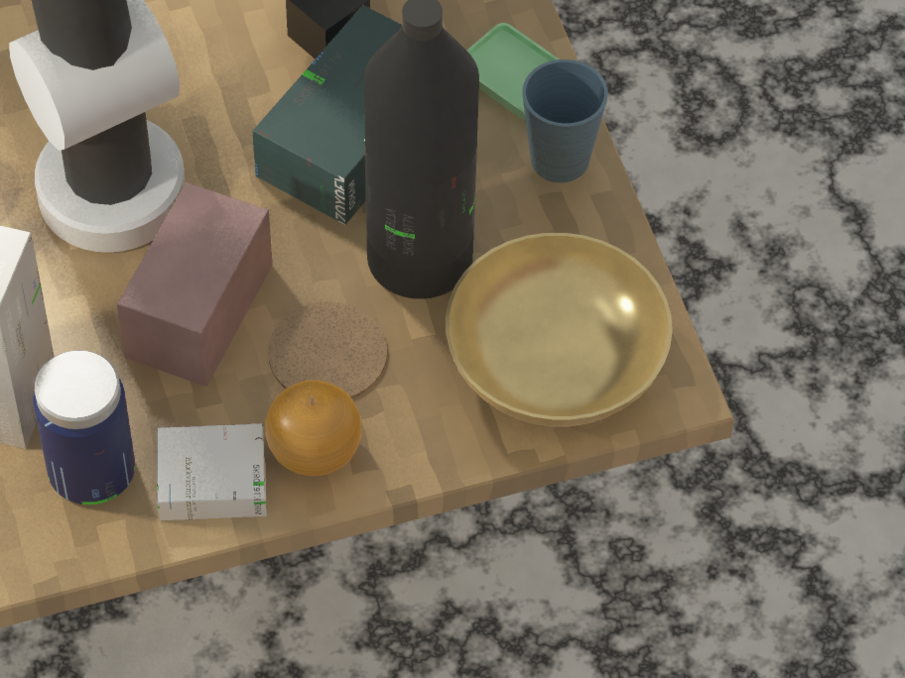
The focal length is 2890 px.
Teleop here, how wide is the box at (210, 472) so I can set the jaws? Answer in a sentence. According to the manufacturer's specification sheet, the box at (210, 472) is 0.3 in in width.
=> It looks closer to 0.3 ft, so I'd double-check that 0.3 in.
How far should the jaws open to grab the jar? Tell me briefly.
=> Probably around 0.2 ft.
